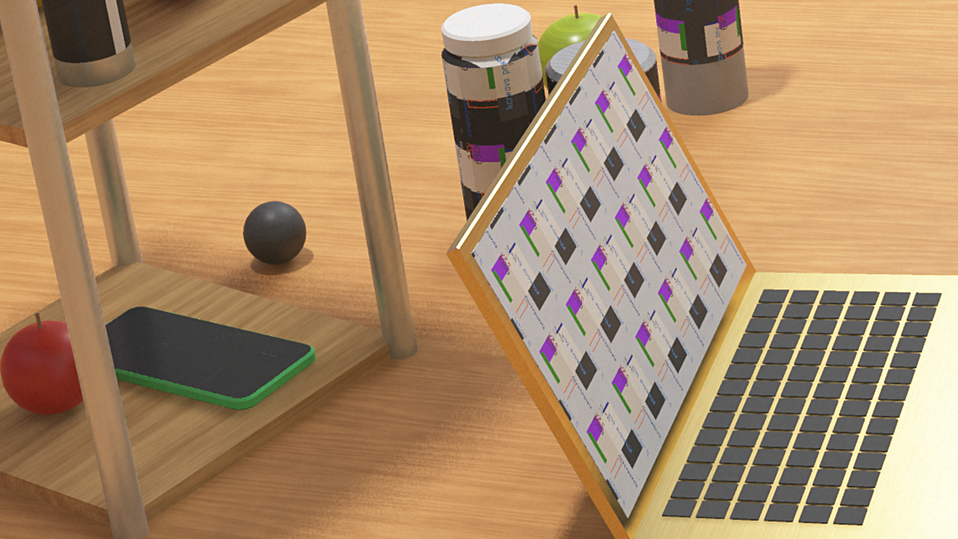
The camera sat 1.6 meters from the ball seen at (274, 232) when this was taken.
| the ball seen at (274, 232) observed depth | 1.6 meters |
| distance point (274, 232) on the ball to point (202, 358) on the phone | 0.12 meters |
